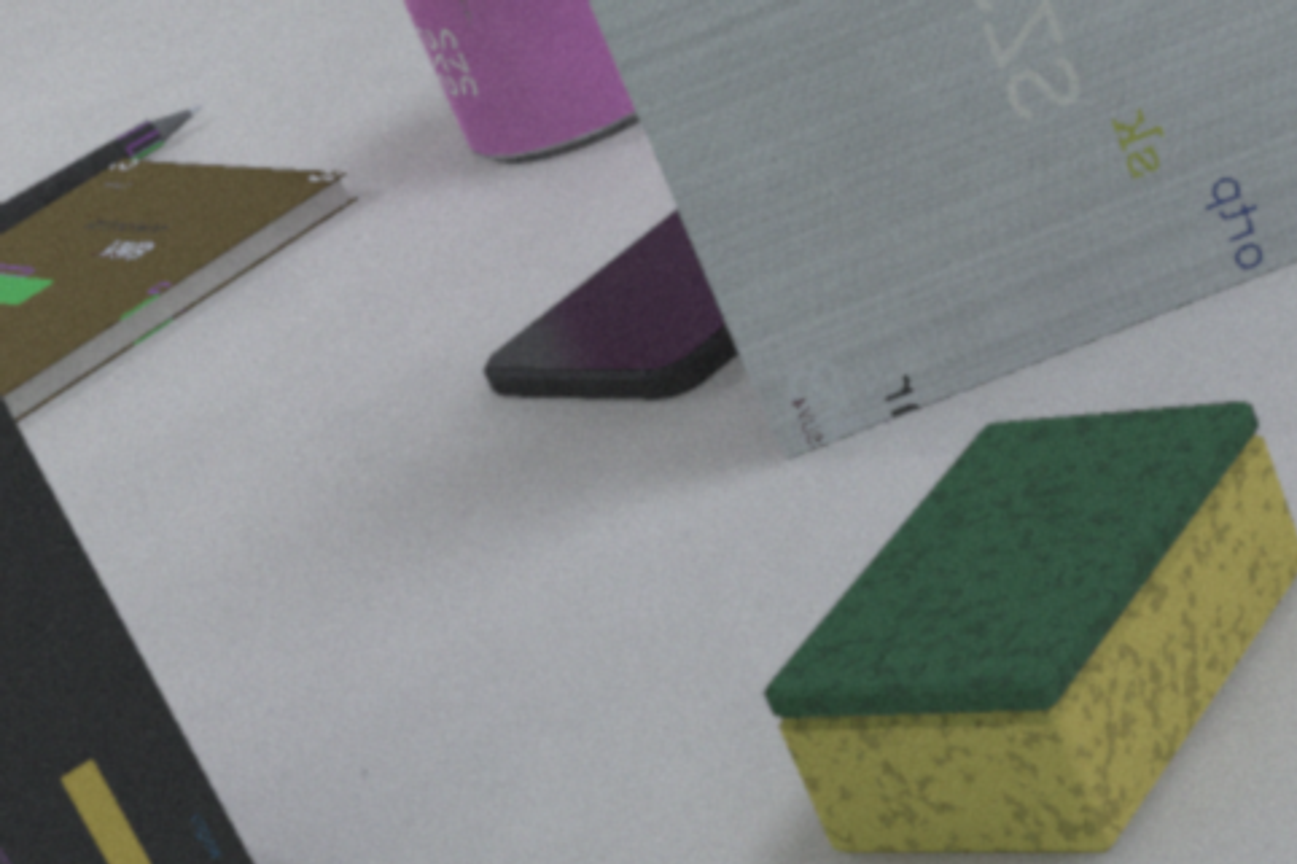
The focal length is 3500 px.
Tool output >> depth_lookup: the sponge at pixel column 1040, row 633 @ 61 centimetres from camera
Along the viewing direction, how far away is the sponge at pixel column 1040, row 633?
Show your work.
Distance = 61.0 cm (given)
No estimate is needed, so the answer is 61.0 cm.
